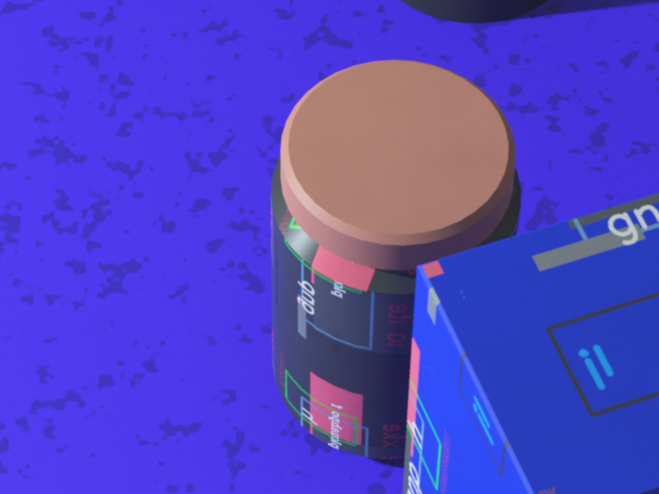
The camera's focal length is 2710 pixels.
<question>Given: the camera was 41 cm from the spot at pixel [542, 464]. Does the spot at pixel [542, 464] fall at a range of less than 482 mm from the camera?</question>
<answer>Yes</answer>
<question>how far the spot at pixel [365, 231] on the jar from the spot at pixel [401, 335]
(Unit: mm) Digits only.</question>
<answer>31</answer>
